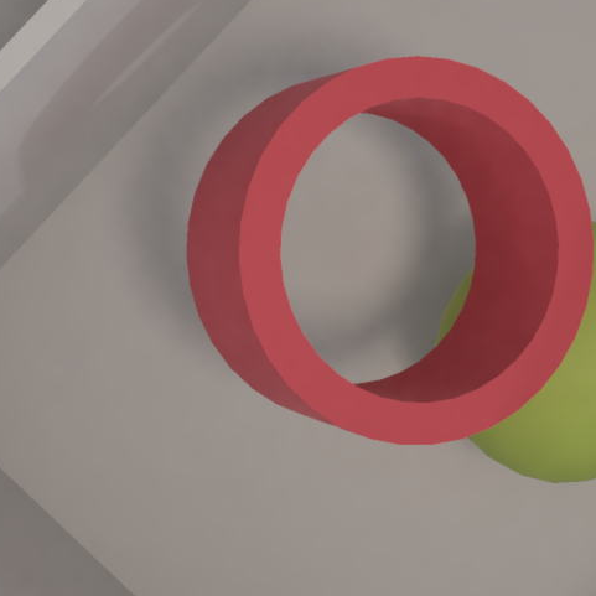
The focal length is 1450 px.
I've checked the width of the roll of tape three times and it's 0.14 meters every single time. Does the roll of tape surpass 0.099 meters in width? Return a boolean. True
